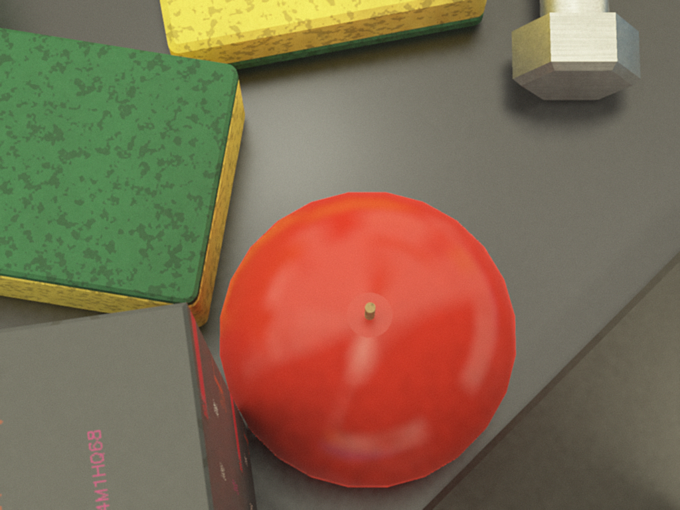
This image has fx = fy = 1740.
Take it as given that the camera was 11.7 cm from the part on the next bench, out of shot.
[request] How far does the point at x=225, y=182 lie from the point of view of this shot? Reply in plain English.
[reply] The camera is 47.8 cm from the point at x=225, y=182.
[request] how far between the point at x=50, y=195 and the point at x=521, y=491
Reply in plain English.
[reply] Just about 14.9 cm.
